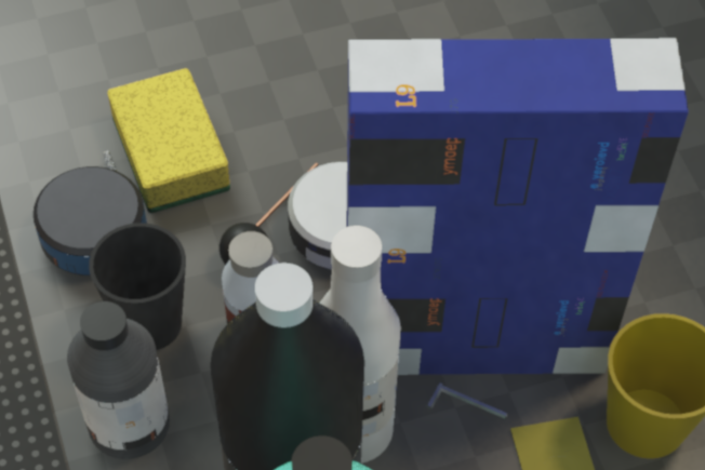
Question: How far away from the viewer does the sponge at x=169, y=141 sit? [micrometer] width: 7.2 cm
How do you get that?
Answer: Physical size ≈ 7.2 cm (as stated)
Endpoints: (126, 156), (211, 124)
Size in pixels = √((211 - 126)² + (156 - 124)²) = 91 px
Focal length ≈ 1480 px
Depth = focal length · physical size / size in pixels = 1480 · 7.2 / 91 = 117.1 cm
